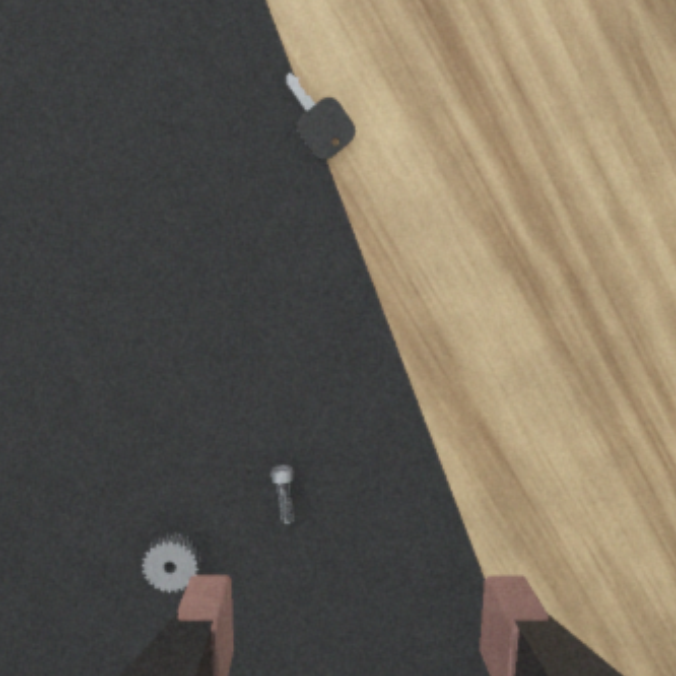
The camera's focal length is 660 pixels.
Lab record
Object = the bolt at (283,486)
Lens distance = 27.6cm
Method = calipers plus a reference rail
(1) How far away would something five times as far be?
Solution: Going by the figure you gave, it's 138cm.
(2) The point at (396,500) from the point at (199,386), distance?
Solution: Measured point to point, the point at (396,500) and the point at (199,386) are 10cm apart.
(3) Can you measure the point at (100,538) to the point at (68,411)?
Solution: The straight-line distance between the point at (100,538) and the point at (68,411) is 6cm.
